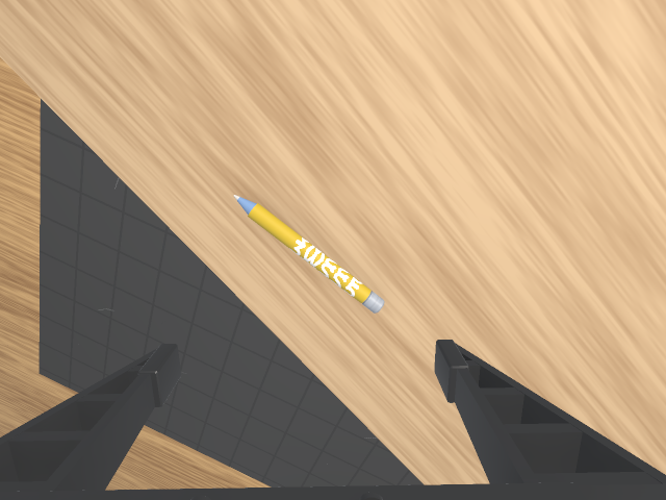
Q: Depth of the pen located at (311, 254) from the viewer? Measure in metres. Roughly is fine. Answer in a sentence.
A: The pen located at (311, 254) has a depth from the camera of 0.26 meters.
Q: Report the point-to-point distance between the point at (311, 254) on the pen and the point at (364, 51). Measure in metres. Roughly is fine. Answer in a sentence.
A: In the real scene, the point at (311, 254) on the pen and the point at (364, 51) are separated by 0.12 meters, point to point.
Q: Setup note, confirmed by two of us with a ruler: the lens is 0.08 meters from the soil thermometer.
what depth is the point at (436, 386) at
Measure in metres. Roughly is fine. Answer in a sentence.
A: The camera is separated from the point at (436, 386) by 0.29 meters.
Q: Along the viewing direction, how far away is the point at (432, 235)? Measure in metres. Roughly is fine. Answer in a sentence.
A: The point at (432, 235) is at a depth of 0.25 meters.
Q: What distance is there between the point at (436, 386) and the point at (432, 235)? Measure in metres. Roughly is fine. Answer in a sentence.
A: Between the point at (436, 386) and the point at (432, 235), the distance is 0.12 meters.
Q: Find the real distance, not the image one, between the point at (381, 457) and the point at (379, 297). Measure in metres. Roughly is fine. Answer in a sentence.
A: As the crow flies, the point at (381, 457) to the point at (379, 297) is 0.16 meters.
